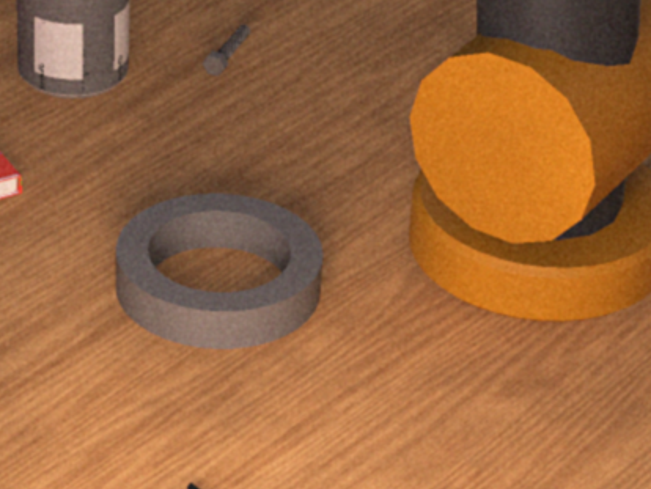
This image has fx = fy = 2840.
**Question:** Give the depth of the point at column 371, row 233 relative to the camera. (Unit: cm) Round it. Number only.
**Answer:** 157

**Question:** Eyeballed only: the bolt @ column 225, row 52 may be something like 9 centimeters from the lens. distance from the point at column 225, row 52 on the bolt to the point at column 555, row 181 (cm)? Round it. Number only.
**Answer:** 31

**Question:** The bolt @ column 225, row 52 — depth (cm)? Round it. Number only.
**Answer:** 171

